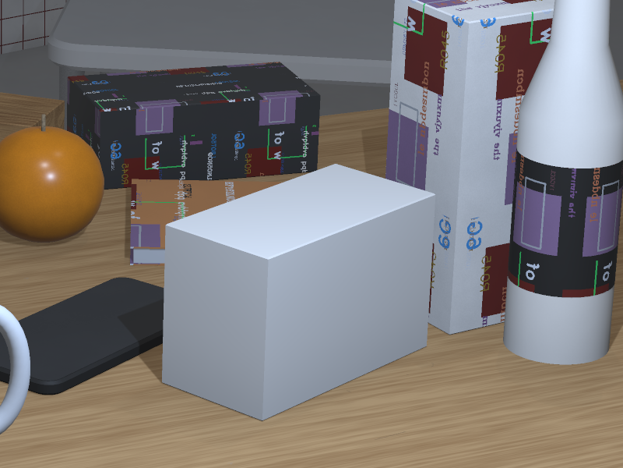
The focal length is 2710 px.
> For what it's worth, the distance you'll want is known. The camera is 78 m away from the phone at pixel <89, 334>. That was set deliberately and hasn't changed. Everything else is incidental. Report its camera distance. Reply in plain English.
About 1.5 m, going by the photo. Is 78 m a typo?
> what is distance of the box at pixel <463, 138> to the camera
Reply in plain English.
The box at pixel <463, 138> sits about 1.5 m away.
